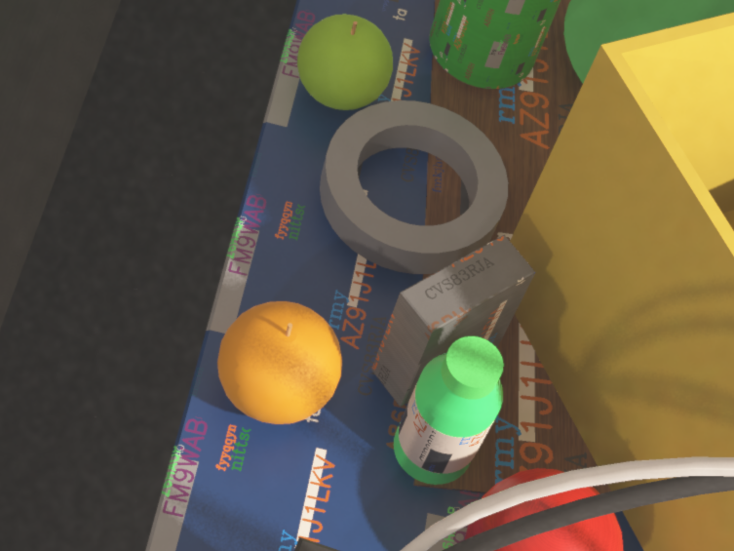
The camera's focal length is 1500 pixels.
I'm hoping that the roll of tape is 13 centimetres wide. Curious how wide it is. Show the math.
Distance ≈ 91.6 cm
Edge pixels: (326, 158), (500, 216)
Span in the image = √((500 − 326)² + (216 − 158)²) = 183 px
Real span = distance × span in the image ÷ focal length = 91.6 × 183 ÷ 1500 = 11.2 cm
